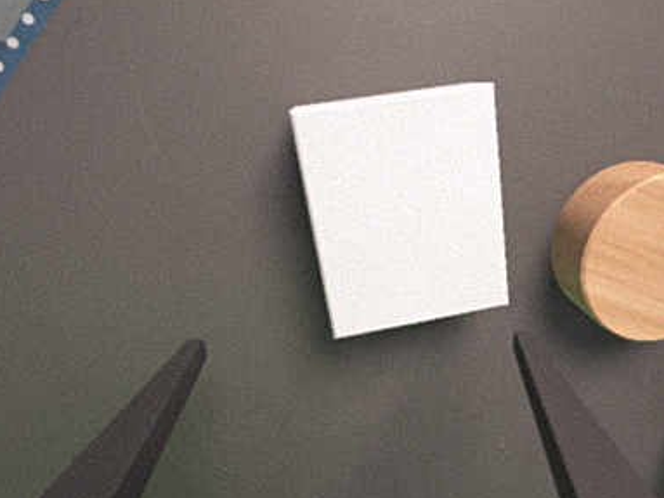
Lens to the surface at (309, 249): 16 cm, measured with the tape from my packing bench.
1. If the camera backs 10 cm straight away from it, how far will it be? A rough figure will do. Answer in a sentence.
That would be 26 cm.
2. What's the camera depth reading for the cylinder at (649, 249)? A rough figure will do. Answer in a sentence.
That's 14 cm.
